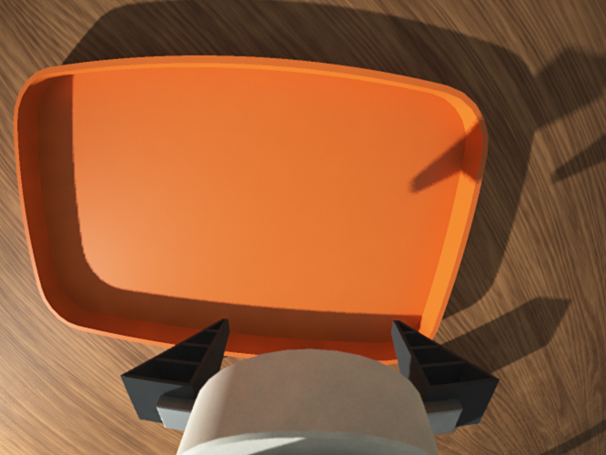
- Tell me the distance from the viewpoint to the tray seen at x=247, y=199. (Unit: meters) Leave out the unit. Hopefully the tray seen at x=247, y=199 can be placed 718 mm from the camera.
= 0.172
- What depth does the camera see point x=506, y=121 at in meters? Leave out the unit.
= 0.162
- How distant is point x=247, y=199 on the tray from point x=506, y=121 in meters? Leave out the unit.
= 0.152
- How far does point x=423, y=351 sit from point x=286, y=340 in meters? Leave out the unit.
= 0.103
